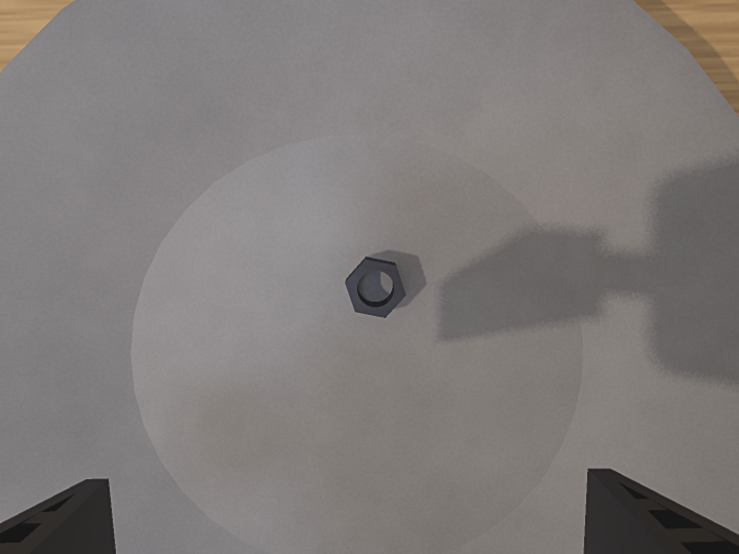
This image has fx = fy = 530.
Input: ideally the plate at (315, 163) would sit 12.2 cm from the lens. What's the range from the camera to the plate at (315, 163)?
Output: 15.9 cm
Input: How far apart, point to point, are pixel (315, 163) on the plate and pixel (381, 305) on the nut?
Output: 4.7 cm
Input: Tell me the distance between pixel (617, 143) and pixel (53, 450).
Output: 19 cm
